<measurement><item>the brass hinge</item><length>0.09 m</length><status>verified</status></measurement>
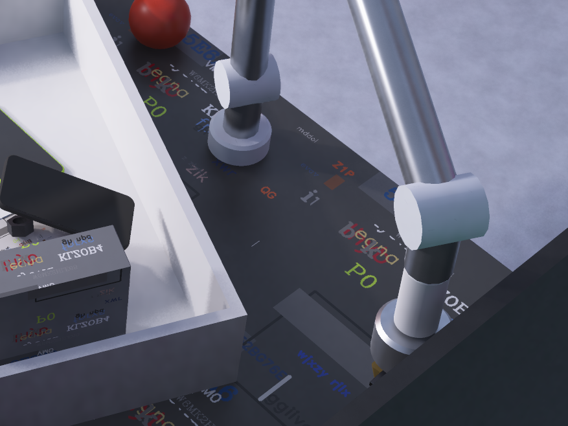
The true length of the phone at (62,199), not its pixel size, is 0.16 m.
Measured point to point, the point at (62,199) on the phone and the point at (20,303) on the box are 0.2 m apart.
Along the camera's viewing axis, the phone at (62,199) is 1.71 m out.
